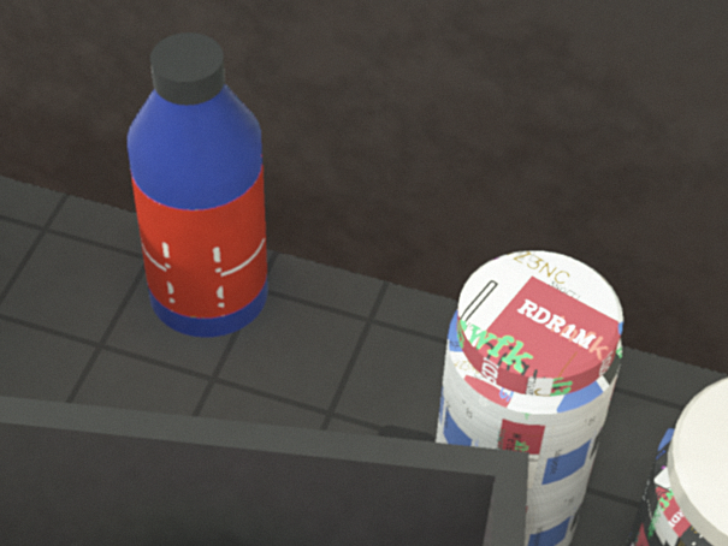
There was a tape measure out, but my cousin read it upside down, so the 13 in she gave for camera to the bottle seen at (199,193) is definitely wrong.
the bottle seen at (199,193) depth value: 25 in.
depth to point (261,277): 28 in.
